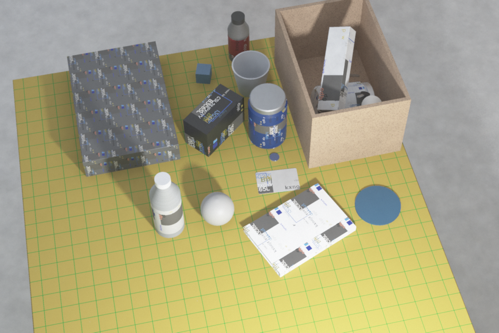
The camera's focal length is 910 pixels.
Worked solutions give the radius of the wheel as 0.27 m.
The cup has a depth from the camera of 2.03 m.
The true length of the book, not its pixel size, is 0.19 m.
